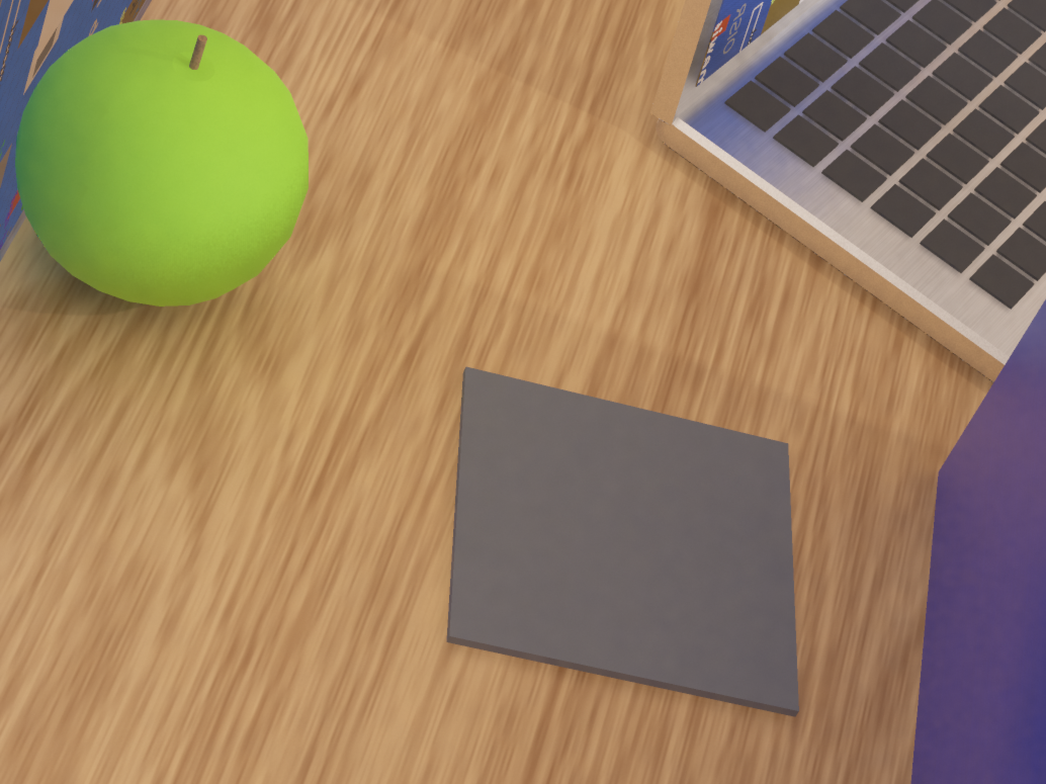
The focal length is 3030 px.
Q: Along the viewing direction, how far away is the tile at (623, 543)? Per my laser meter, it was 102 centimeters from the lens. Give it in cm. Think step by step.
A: Depth = 102.0 cm (your figure)
Answer: 102.0 cm
